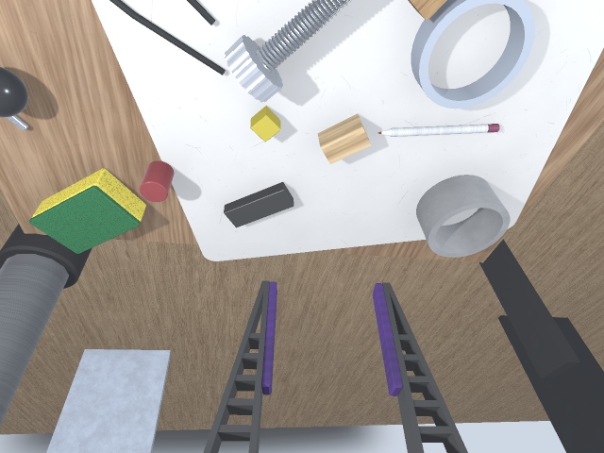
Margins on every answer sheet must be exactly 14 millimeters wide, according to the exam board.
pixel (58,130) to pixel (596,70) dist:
512 millimeters
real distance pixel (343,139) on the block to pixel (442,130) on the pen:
104 millimeters
